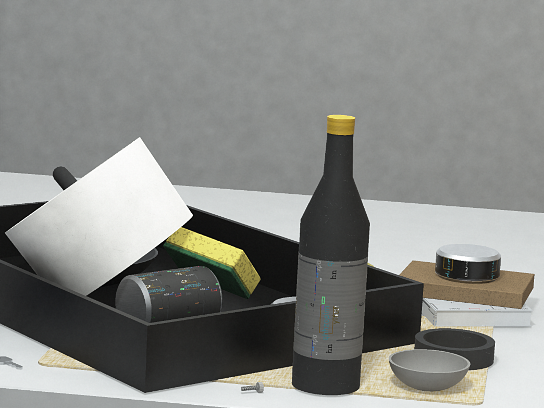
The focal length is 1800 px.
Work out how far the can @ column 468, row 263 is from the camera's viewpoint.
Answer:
2.31 m
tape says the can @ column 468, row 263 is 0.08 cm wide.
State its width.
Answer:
About 0.08 m, going by the photo. Is 0.08 cm a typo?
